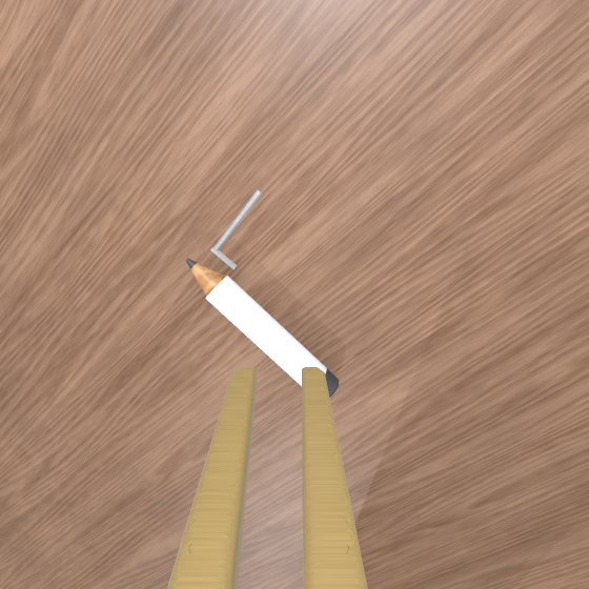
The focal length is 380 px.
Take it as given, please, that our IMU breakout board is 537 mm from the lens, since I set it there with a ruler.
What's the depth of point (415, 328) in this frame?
approximately 204 mm
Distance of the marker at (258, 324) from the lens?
approximately 201 mm
